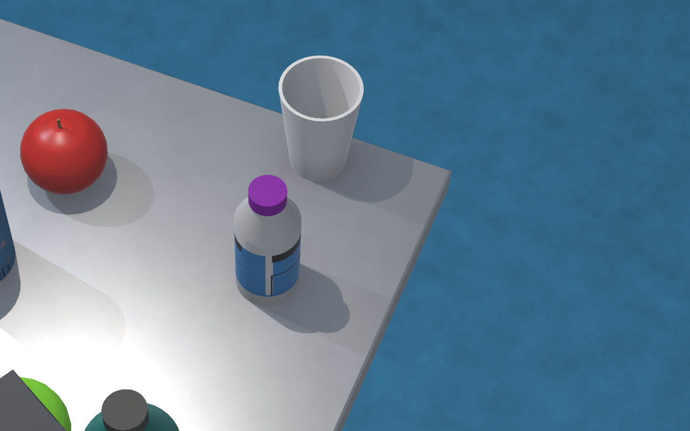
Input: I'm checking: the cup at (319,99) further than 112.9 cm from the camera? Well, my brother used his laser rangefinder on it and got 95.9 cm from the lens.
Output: No.
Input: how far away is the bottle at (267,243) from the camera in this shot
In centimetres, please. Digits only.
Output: 85.8
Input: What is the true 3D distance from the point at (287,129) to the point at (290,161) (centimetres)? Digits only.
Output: 4.2
